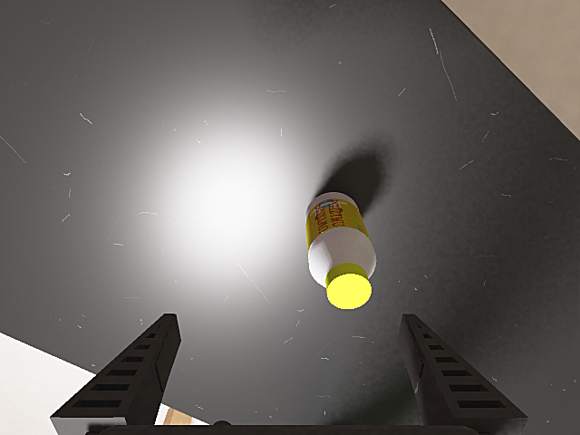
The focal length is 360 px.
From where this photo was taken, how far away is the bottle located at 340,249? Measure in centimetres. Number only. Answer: 25.9
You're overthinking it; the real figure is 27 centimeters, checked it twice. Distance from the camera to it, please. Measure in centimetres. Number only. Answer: 27
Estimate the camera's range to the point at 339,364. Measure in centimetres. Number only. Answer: 45.6
